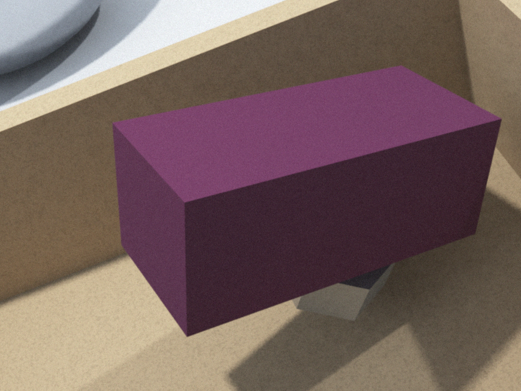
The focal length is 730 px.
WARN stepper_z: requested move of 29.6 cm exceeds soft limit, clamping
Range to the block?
17.4 cm

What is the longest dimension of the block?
10.7 cm

